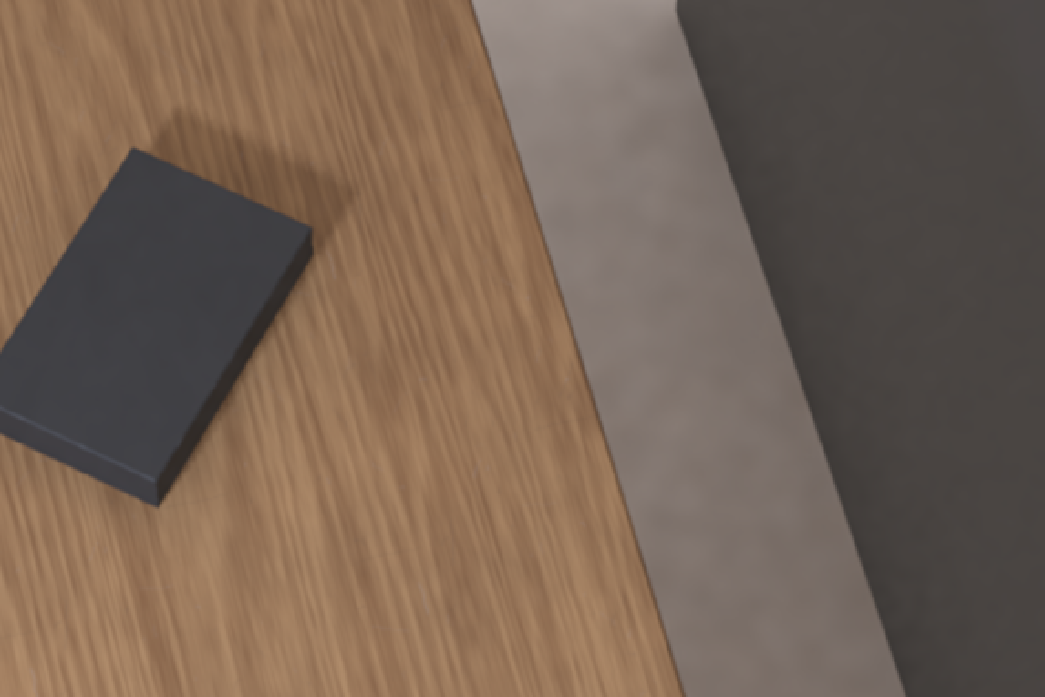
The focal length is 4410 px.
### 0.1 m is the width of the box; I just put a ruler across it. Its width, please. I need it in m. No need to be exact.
0.1

